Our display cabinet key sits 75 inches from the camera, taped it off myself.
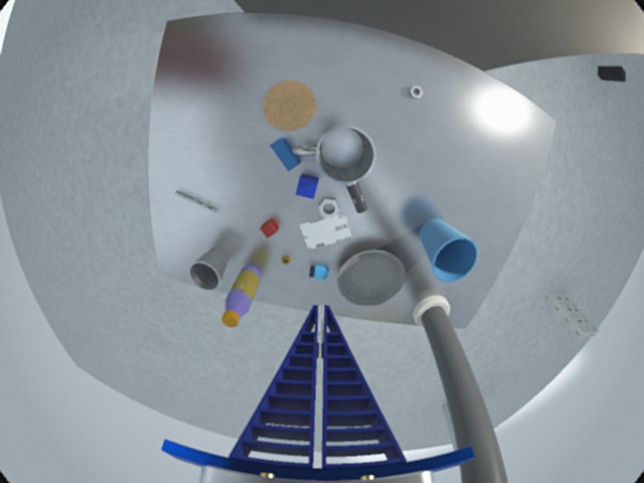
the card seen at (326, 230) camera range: 17.8 inches
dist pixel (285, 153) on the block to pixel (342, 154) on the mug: 3.7 inches
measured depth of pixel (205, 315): 64.3 inches
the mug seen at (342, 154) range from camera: 15.2 inches
